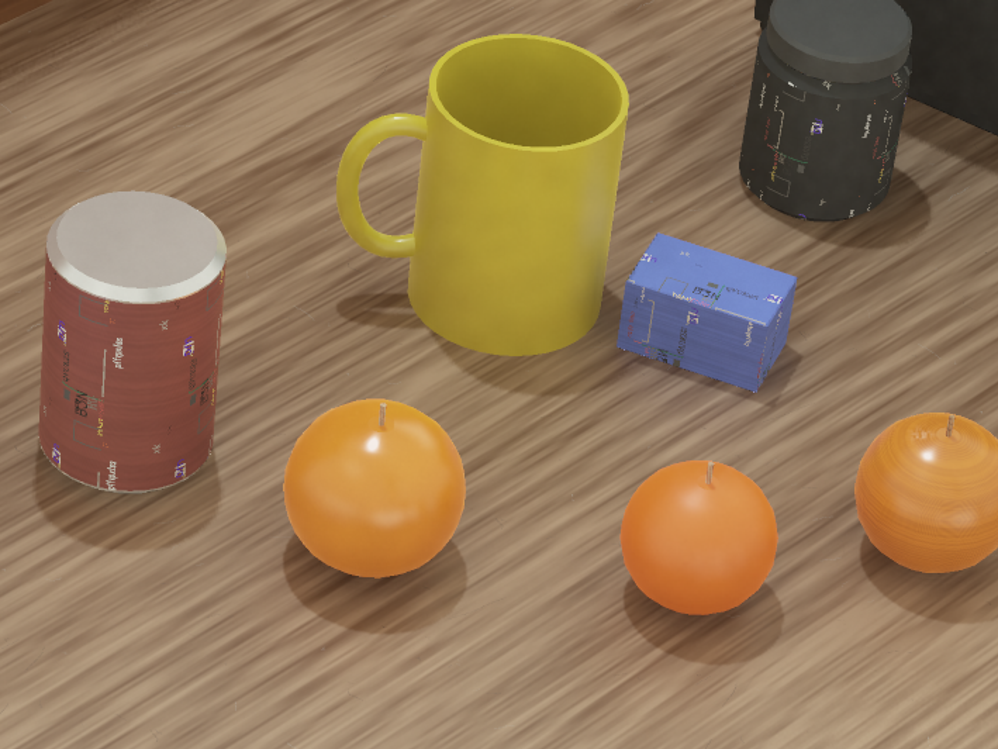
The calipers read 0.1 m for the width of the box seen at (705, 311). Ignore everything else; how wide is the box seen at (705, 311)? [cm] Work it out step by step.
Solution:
Real size = 10.0 cm (your figure)
No estimate is needed, so the answer is 10.0 cm.
